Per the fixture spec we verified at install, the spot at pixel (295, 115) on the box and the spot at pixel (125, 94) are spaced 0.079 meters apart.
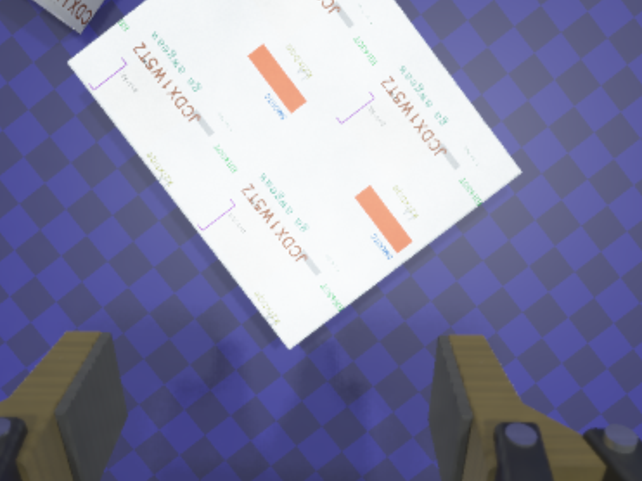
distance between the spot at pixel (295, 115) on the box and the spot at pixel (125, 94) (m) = 0.079
